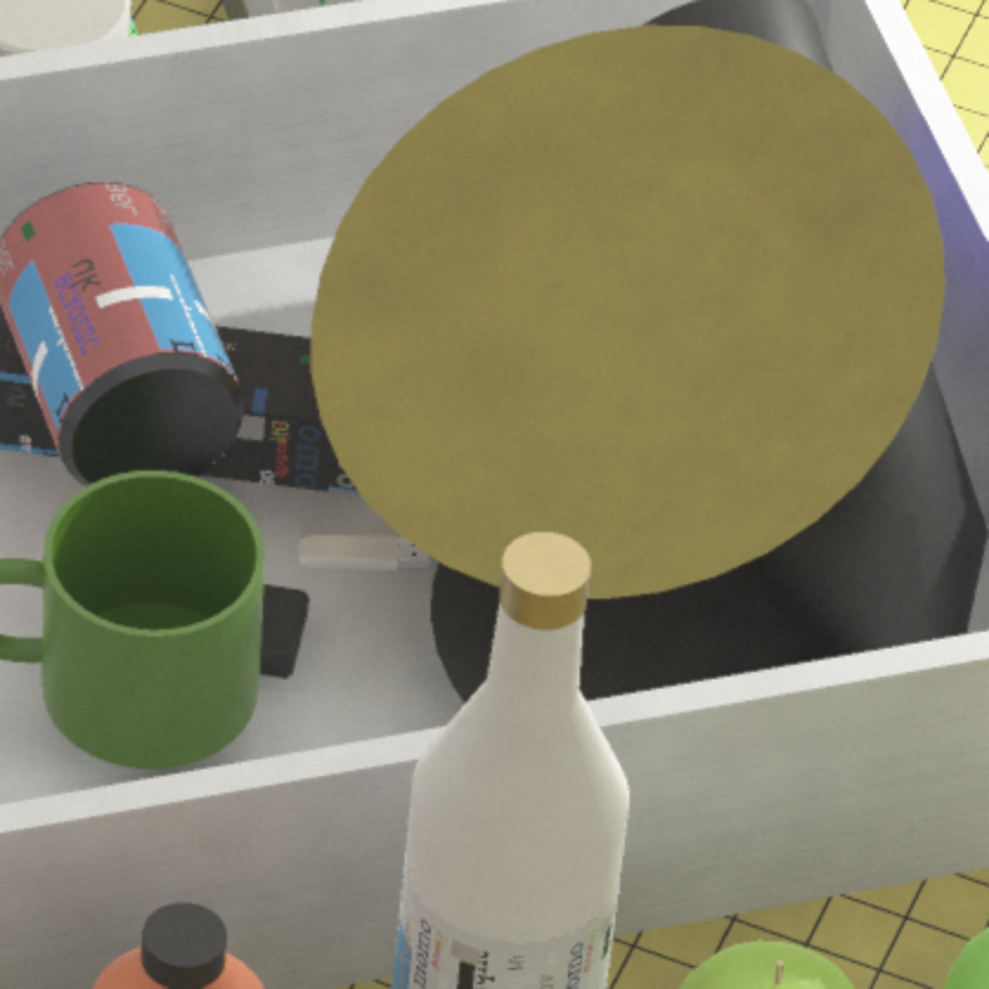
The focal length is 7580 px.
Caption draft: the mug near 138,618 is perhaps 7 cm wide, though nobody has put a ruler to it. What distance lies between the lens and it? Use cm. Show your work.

True span ≈ 10.7 cm
Endpoints: (47, 707), (244, 509)
Span in pixels = √((244 - 47)² + (707 - 509)²) = 279 px
Depth = focal length · true span / span in pixels = 7580 · 10.7 / 279 = 290.7 cm
